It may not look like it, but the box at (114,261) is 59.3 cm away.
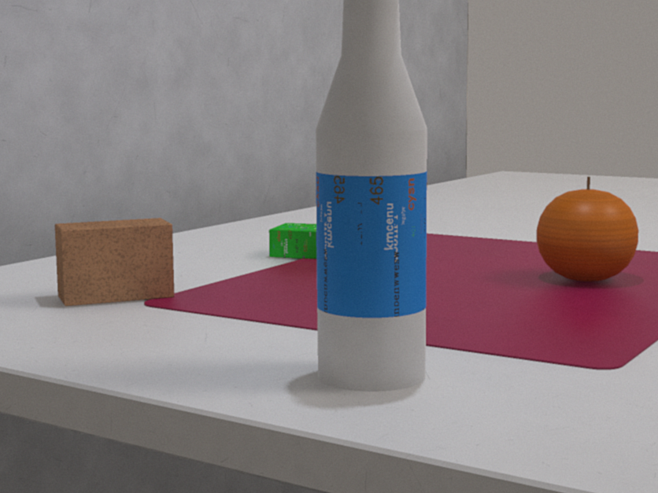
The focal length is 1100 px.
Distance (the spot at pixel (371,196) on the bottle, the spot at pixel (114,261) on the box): 21.9 cm.
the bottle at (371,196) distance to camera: 42 cm.
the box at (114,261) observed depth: 59.3 cm.
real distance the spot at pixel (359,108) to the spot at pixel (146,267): 22.2 cm.
